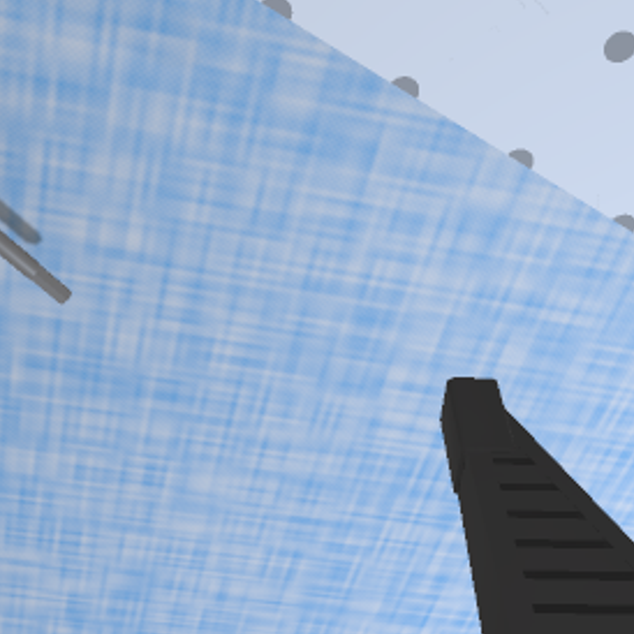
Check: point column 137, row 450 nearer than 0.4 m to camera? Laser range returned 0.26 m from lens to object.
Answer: yes
